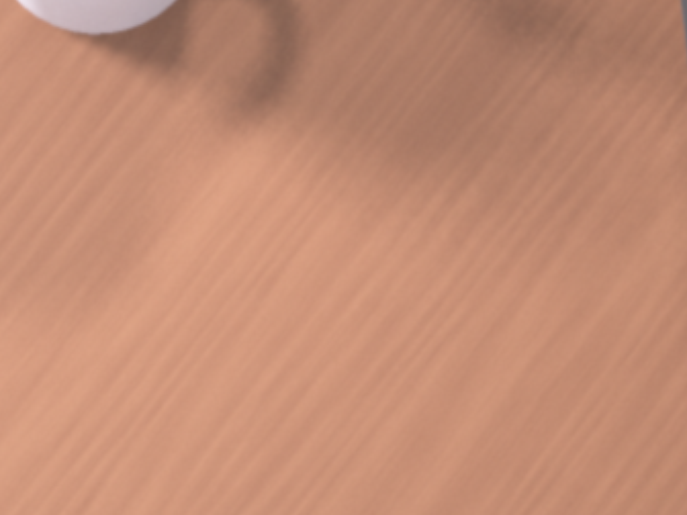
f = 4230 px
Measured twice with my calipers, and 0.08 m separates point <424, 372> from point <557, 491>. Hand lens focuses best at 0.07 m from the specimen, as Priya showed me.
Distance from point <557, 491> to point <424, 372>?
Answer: 0.08 m.
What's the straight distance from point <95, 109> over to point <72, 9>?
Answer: 0.05 m.
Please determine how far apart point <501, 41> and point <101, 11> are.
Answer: 0.18 m.
